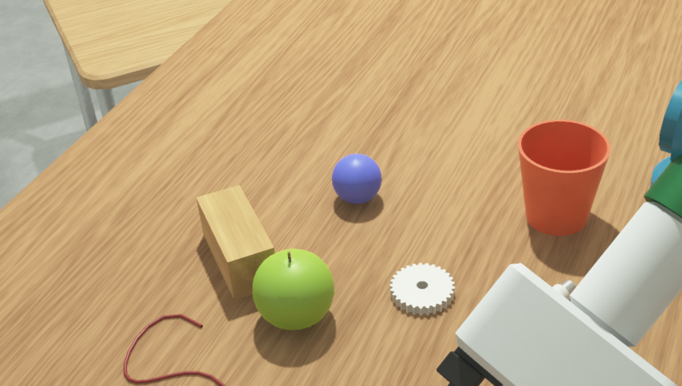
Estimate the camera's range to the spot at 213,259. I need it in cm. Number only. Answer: 90.4
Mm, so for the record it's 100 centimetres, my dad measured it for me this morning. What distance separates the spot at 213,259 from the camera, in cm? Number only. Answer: 100
